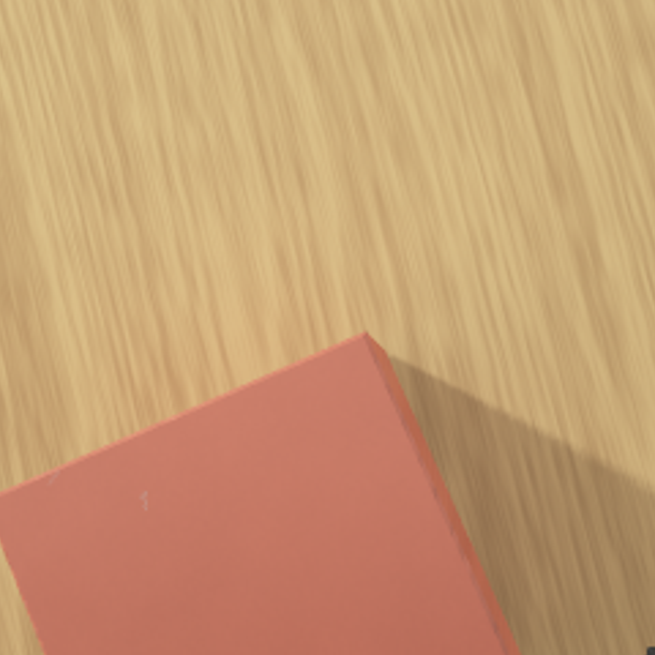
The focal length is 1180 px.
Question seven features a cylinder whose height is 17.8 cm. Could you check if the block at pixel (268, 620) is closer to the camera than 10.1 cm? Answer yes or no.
No
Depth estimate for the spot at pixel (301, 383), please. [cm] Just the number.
13.8
